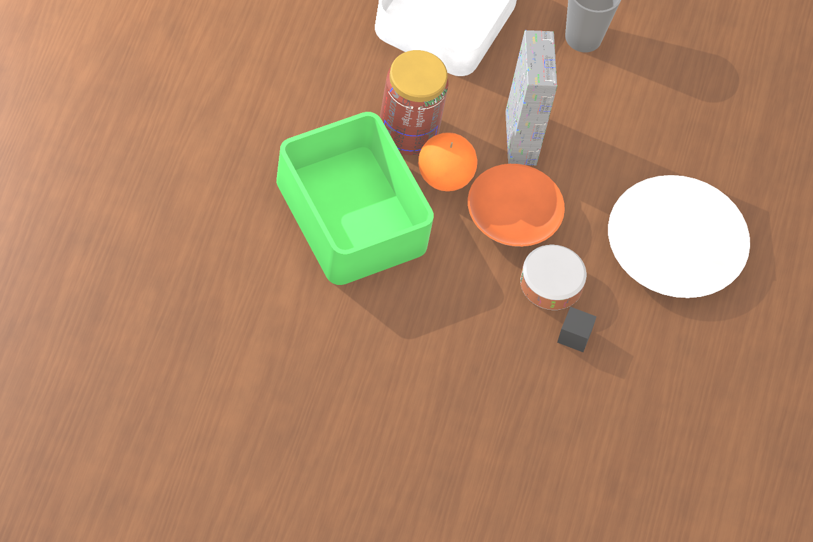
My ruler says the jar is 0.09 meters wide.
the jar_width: 0.09 meters
